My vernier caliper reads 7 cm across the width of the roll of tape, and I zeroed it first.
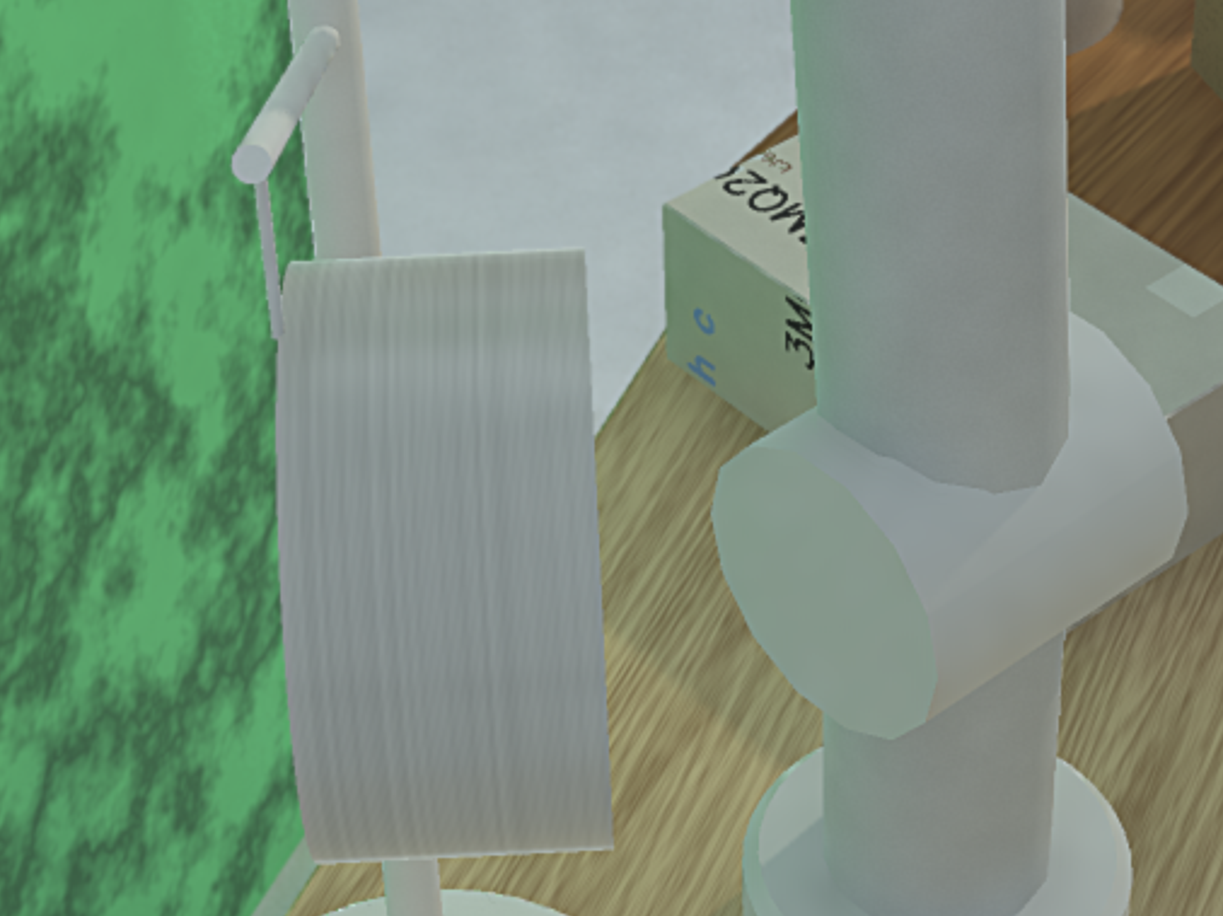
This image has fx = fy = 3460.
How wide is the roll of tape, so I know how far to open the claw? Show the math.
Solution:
Real size ≈ 7.0 cm (as stated)
Answer: 7.0 cm
